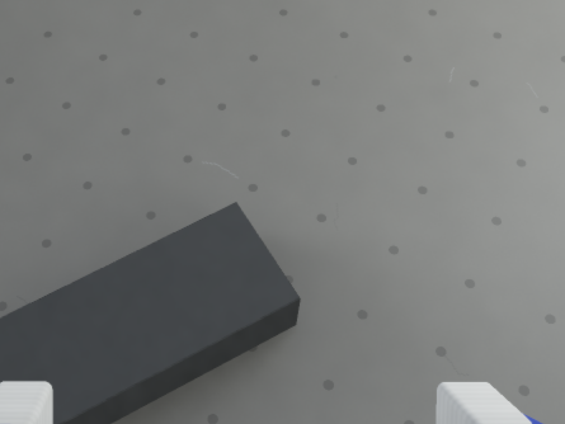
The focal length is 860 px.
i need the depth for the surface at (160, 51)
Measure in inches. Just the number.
13.3
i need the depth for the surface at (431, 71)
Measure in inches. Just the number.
13.3
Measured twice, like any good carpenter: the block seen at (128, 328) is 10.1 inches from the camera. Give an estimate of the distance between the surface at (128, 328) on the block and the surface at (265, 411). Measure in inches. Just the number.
2
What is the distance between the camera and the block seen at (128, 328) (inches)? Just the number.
10.1
